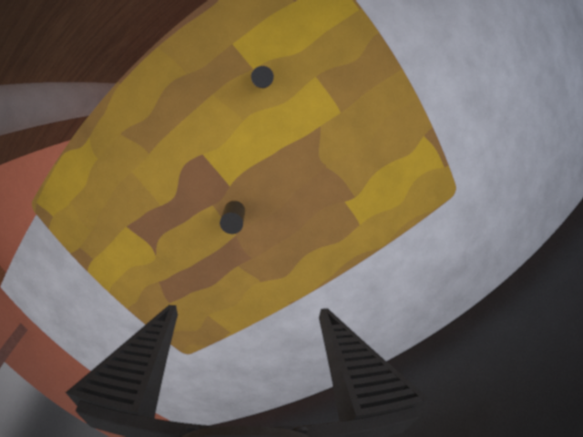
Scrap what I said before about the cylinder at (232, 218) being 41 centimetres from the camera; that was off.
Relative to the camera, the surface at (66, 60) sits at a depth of 43 centimetres.
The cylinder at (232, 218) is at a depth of 30 centimetres.
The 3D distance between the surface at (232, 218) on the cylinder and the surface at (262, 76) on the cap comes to 16 centimetres.
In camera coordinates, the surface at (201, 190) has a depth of 32 centimetres.
